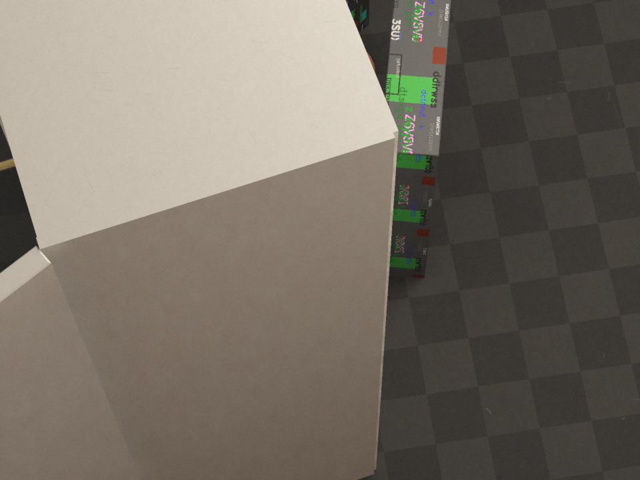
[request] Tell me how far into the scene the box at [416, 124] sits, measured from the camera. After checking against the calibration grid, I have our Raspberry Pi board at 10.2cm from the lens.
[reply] Roughly 145.5cm
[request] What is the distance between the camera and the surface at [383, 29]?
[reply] Roughly 181.6cm
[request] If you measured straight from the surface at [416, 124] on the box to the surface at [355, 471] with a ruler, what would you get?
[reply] Roughly 34.9cm
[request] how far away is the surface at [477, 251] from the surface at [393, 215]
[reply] Roughly 17.6cm
